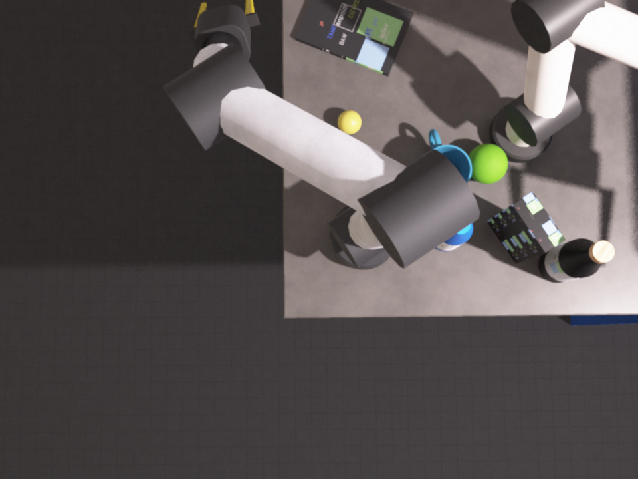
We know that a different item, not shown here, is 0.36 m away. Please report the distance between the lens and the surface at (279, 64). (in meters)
That's 2.39 m.
